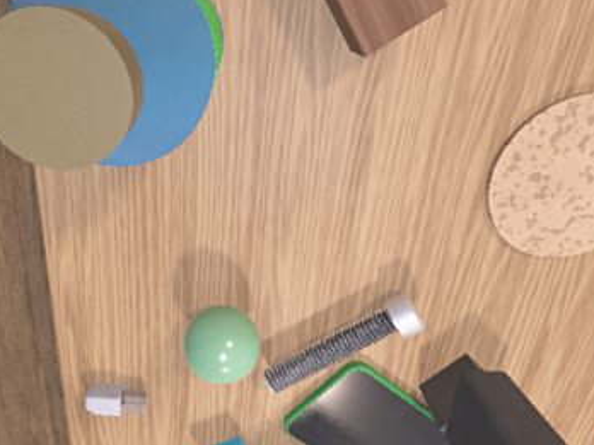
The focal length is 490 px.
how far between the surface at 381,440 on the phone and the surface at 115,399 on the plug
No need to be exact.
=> I get 17 centimetres.
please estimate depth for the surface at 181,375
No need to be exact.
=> Somewhere near 30 centimetres.
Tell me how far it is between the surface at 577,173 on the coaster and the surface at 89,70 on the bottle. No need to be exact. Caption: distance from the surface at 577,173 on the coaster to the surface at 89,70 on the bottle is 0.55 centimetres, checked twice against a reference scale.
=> About 25 centimetres, going by the photo. Is 0.55 centimetres a typo?
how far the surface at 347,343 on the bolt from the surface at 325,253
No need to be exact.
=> roughly 5 centimetres
